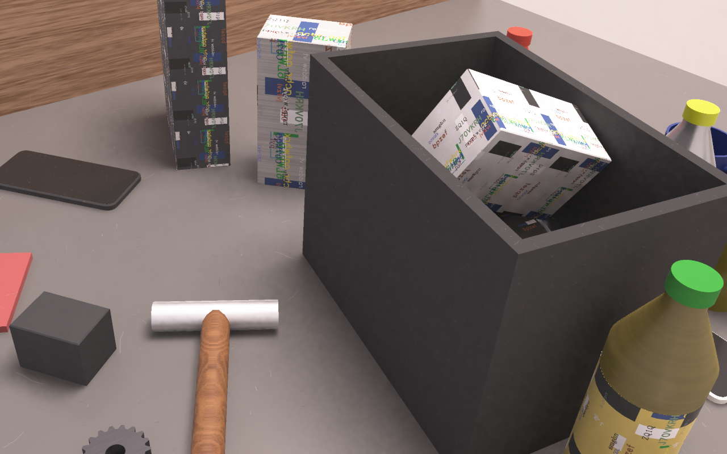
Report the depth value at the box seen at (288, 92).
Roughly 79.1 cm
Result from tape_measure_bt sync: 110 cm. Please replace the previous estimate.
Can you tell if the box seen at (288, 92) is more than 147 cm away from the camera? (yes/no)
No
